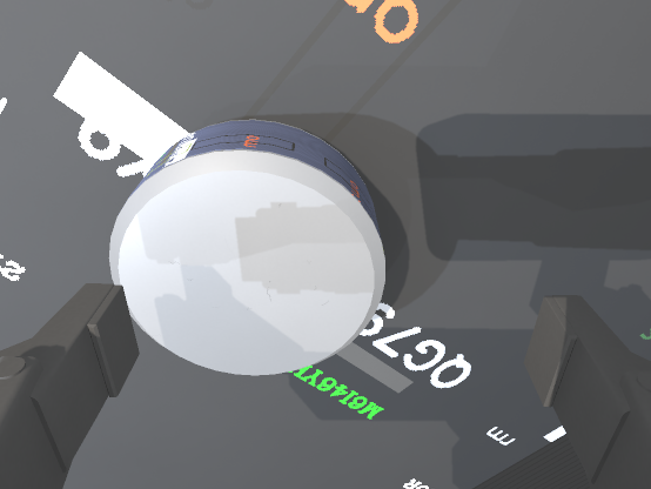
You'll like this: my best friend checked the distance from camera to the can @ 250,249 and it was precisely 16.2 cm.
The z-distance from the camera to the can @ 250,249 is 16.2 cm.
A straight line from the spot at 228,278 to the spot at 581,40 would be 15.1 cm long.
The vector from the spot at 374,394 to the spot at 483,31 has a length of 18.7 cm.
